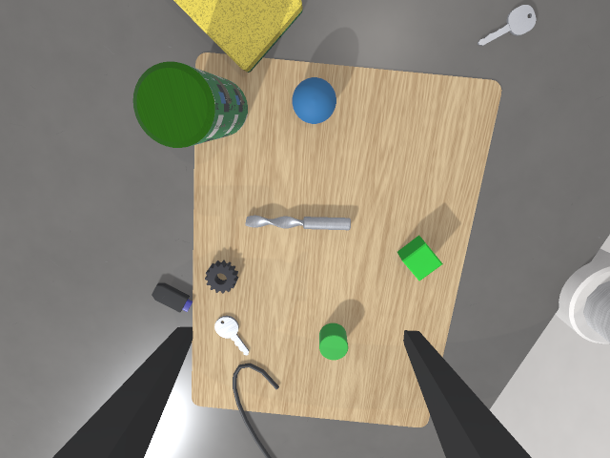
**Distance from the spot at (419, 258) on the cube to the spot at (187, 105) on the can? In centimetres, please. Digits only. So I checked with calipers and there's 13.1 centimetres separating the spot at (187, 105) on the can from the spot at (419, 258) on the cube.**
13.1

